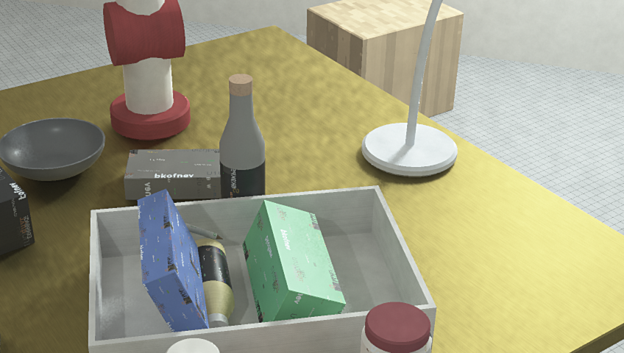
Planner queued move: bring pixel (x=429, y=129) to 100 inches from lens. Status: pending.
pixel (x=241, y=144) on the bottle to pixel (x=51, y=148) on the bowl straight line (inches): 16.4
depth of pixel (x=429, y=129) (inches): 59.1
